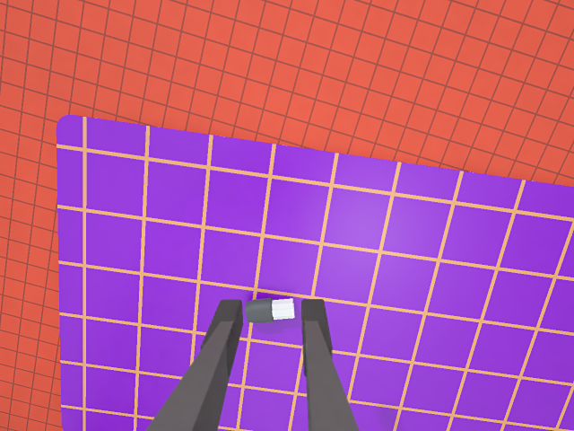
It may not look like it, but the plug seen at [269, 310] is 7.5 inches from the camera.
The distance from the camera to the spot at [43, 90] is 7 inches.
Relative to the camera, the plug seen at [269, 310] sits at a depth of 7.5 inches.
